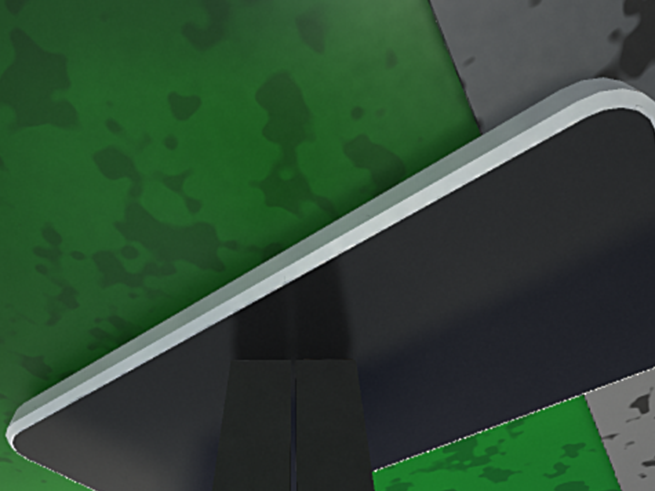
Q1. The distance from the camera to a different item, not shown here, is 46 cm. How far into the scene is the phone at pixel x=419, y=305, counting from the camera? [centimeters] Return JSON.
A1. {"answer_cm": 9}

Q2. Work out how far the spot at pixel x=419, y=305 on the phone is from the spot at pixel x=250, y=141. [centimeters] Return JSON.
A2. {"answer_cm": 4}

